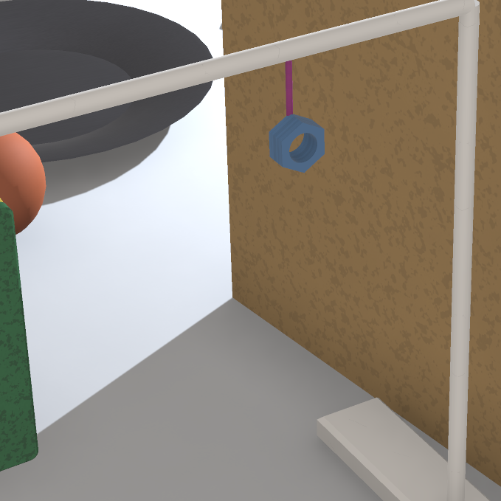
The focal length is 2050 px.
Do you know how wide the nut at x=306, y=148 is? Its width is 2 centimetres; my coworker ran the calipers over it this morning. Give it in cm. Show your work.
Physical size = 2.0 cm (given)
So the width is 2.0 cm.
